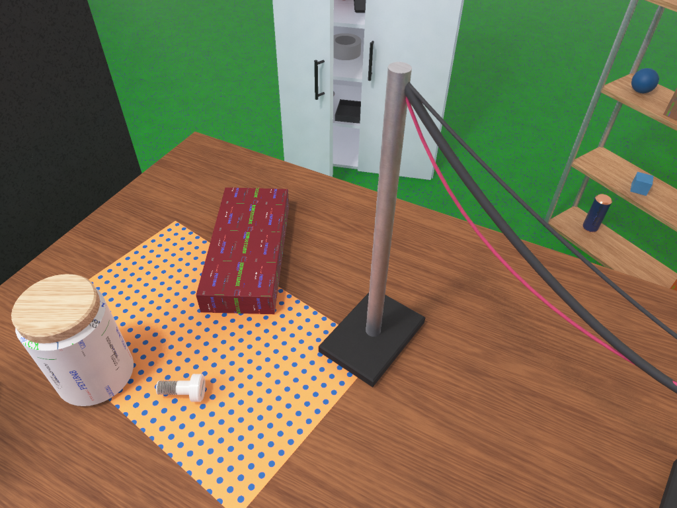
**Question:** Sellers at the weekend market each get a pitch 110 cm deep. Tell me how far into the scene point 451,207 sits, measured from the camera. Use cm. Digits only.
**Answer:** 195.8

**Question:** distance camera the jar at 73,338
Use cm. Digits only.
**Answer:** 51.6

